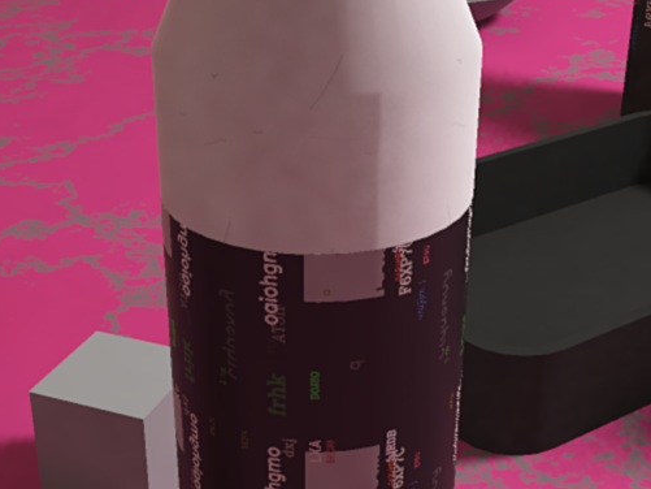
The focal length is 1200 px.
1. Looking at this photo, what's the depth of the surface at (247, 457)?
28.9 cm
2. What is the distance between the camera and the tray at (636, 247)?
60.1 cm
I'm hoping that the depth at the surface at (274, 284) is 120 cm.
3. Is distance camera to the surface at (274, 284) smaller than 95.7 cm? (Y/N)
Y
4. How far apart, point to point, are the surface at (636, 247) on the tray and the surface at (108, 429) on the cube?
30.9 cm
